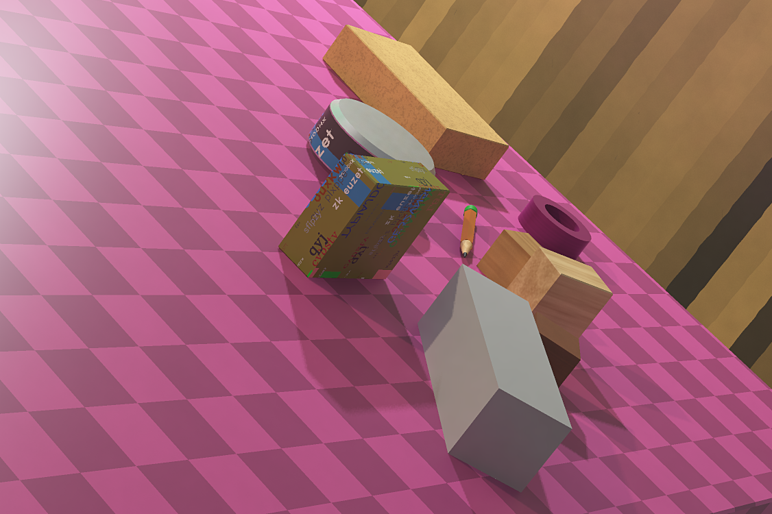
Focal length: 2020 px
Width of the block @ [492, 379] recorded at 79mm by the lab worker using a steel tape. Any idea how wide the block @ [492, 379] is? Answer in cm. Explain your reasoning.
Real size = 7.9 cm (from the question)
So the width is 7.9 cm.
